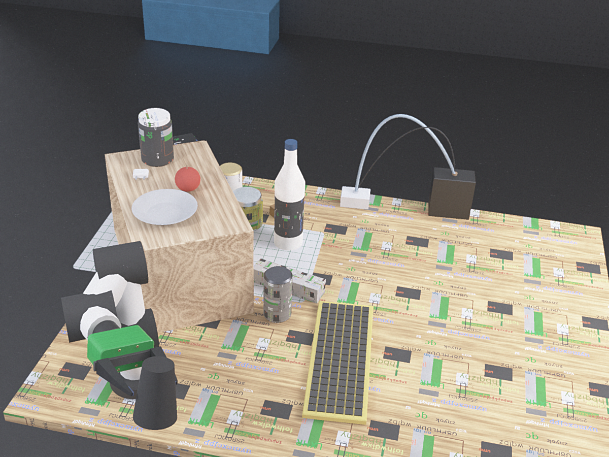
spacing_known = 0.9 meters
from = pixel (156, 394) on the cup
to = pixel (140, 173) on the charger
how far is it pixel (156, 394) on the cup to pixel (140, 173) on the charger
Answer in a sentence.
The straight-line distance between pixel (156, 394) on the cup and pixel (140, 173) on the charger is 0.9 meters.
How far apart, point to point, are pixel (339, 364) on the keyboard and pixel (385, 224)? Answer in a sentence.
The segment joining pixel (339, 364) on the keyboard and pixel (385, 224) has a length of 0.7 meters.
